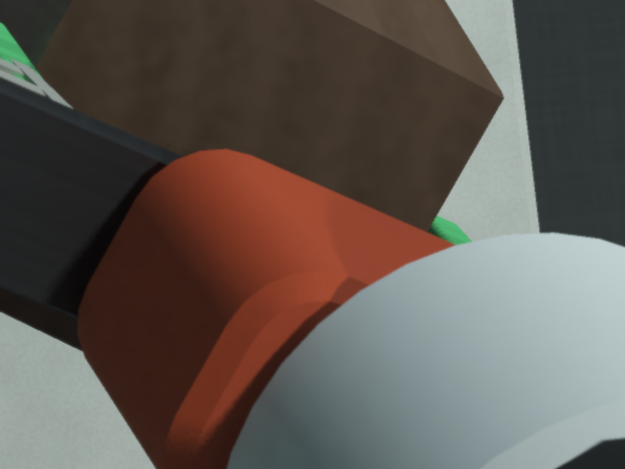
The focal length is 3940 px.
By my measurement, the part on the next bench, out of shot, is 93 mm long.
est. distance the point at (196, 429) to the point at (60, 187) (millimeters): 45
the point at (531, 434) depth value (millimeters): 414
